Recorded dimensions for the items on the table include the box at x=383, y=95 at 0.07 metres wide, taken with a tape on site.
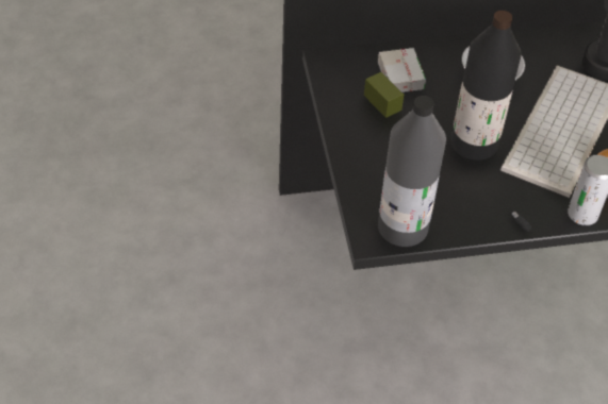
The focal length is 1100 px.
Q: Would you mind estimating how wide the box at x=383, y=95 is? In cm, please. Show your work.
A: True size: about 7.0 cm (your figure)
No estimate is needed, so the answer is 7.0 cm.
